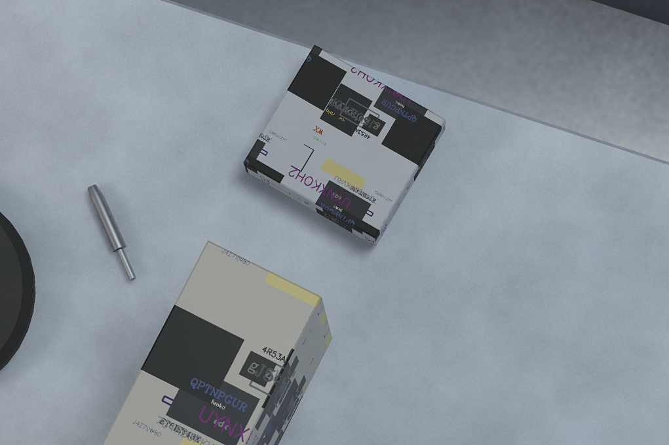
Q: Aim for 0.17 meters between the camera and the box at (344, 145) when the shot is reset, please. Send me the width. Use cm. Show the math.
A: Depth ≈ 149.5 cm
Opposite edges: (277, 106), (412, 184)
Span in pixels = √((412 − 277)² + (184 − 106)²) = 156 px
Focal length ≈ 2880 px
Physical span = depth × span in pixels ÷ focal length = 149.5 × 156 ÷ 2880 = 8.1 cm
